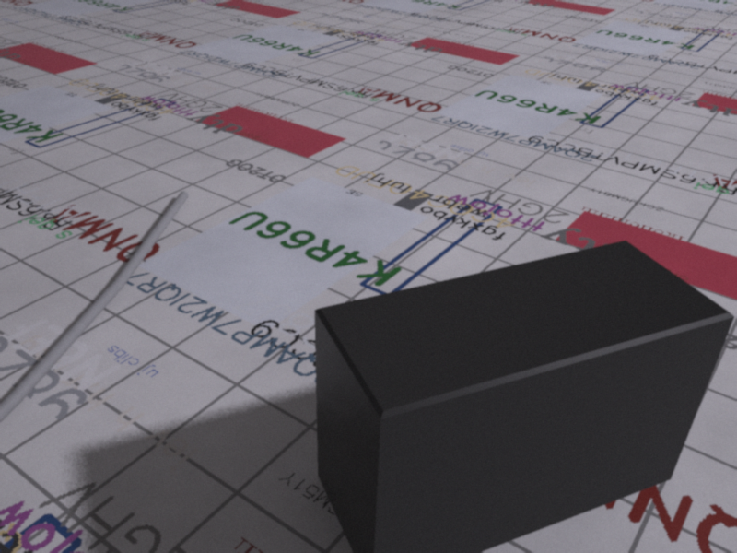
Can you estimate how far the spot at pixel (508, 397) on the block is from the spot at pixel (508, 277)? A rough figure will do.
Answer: about 4cm
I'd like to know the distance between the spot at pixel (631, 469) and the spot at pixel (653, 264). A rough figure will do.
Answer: about 6cm
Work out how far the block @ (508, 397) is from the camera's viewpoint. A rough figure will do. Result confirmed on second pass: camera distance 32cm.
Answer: 32cm
